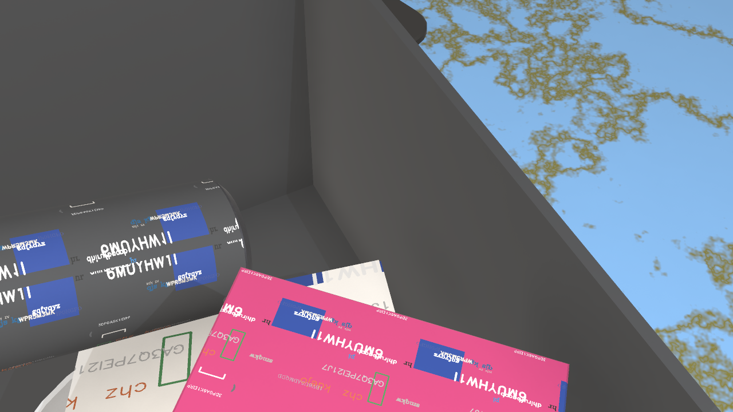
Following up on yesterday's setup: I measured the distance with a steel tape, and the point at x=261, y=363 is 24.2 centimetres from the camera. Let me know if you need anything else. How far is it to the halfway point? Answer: 12.1 centimetres.
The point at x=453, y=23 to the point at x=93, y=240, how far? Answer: Around 36.9 centimetres.
